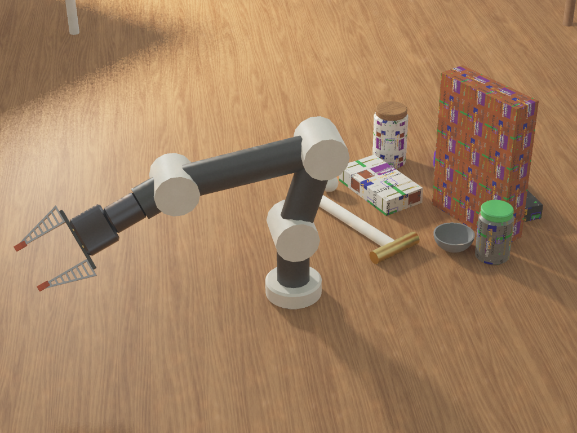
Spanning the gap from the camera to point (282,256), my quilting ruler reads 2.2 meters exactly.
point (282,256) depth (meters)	2.2
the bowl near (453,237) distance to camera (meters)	2.5
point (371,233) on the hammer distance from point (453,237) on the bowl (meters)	0.2
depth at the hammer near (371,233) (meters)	2.5
